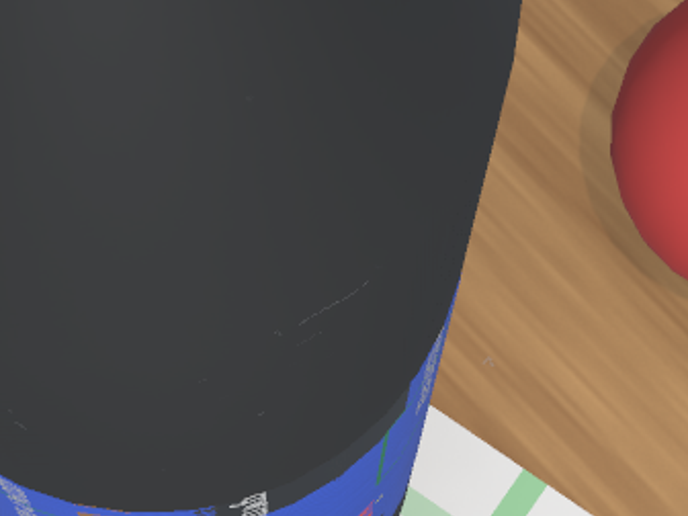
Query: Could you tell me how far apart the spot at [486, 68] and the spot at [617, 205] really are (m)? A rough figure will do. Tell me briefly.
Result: Straight-line distance, the spot at [486, 68] to the spot at [617, 205]: 0.25 m.
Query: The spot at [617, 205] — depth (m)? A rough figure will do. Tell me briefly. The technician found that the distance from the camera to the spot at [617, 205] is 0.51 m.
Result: The distance between the lens and the spot at [617, 205] is 0.51 m.
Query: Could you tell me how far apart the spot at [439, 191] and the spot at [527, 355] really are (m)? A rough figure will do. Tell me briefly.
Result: The straight-line distance between the spot at [439, 191] and the spot at [527, 355] is 0.26 m.
